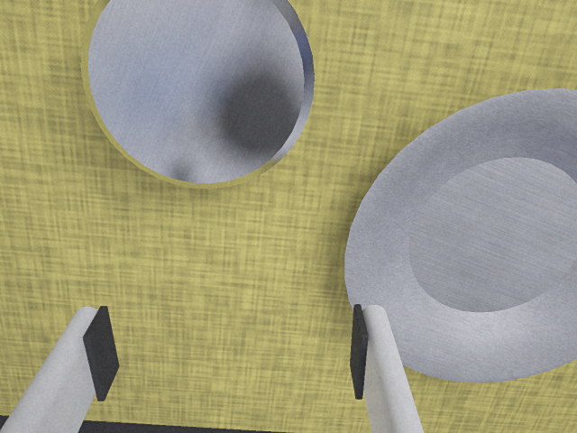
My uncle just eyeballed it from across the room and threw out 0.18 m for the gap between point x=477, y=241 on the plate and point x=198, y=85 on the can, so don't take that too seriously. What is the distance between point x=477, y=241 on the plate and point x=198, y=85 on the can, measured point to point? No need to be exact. 0.16 m.
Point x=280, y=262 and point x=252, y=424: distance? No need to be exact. 0.12 m.
